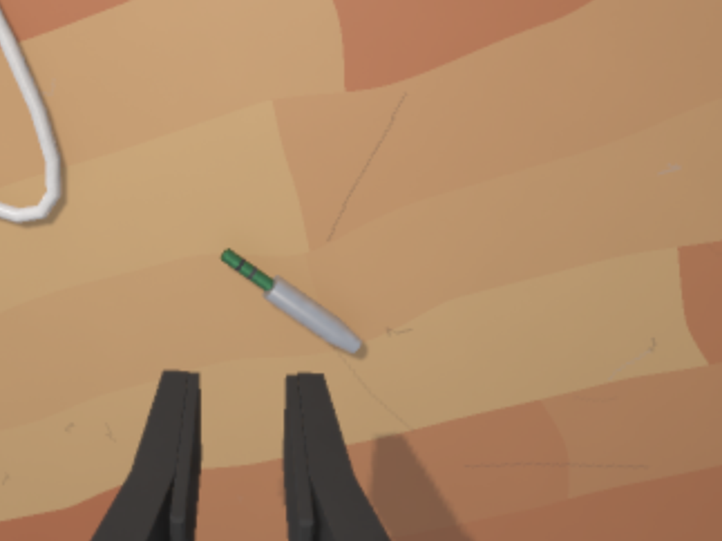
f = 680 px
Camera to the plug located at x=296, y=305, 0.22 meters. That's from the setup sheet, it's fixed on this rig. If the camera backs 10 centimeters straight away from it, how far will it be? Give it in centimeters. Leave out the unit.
32

